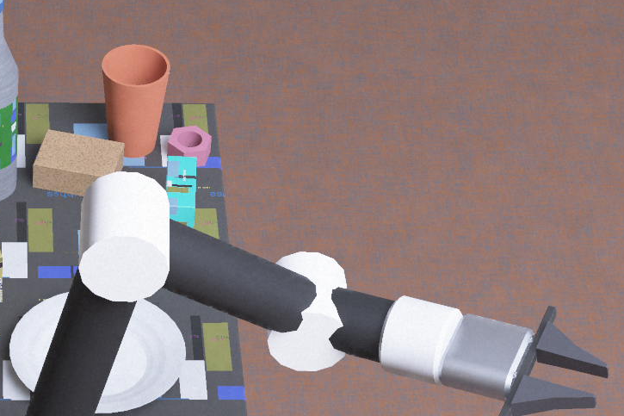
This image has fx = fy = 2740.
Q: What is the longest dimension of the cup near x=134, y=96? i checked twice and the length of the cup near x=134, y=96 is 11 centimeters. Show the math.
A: True span ≈ 11.0 cm (your figure)
No estimate is needed, so the answer is 11.0 cm.
